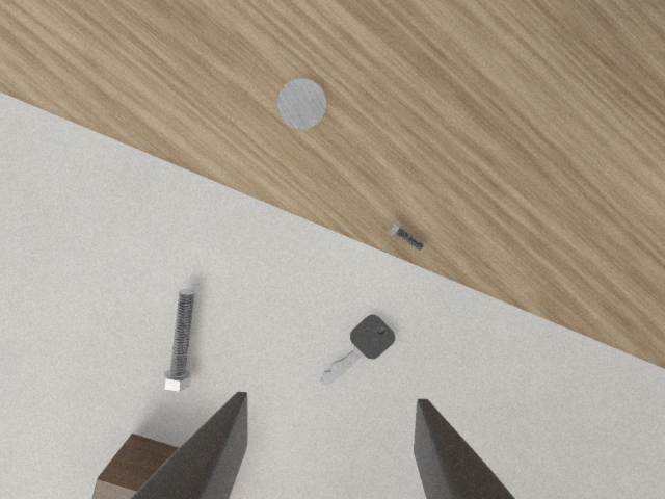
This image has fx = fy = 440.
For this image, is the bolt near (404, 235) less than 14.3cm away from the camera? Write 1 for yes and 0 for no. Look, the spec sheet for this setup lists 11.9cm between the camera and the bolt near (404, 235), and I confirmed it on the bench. 1
